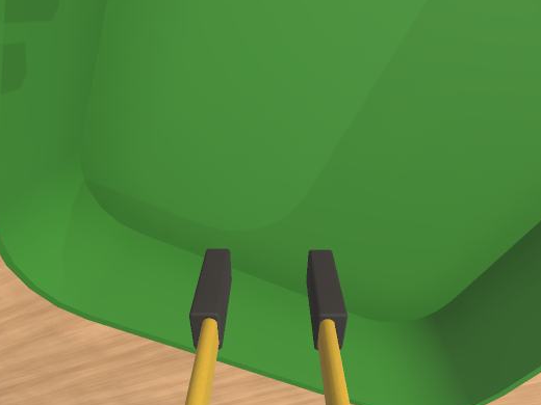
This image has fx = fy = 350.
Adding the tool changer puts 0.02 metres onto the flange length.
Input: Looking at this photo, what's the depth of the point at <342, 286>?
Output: 0.247 metres
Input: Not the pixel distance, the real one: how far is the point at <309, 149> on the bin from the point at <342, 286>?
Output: 0.107 metres
